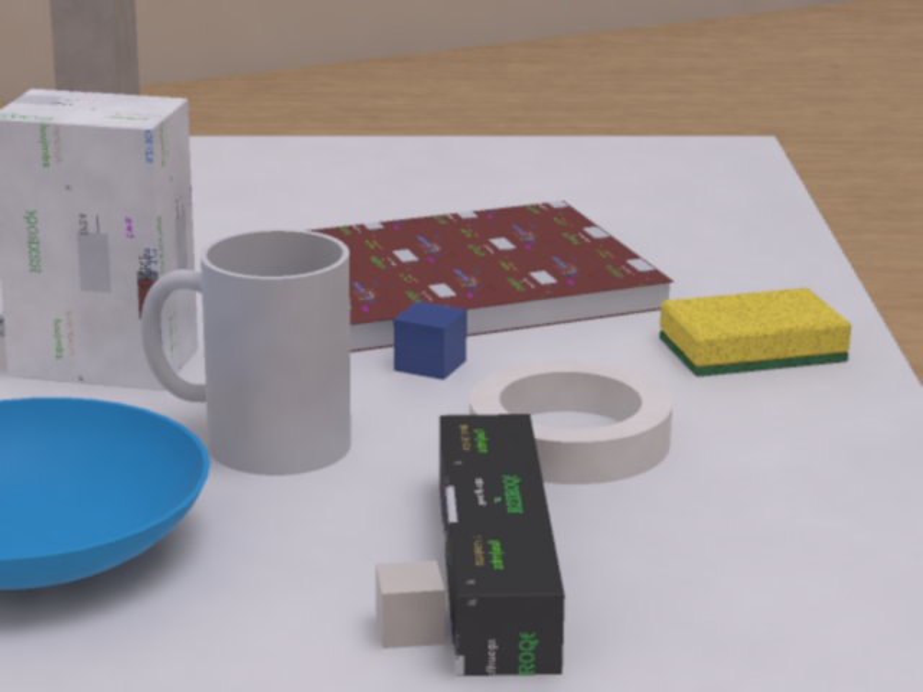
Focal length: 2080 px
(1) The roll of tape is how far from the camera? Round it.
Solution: Around 115cm
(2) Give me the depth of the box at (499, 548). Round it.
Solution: Around 92cm
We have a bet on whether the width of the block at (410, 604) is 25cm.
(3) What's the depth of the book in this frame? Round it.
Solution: Around 131cm
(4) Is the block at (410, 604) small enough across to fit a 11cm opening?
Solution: Yes
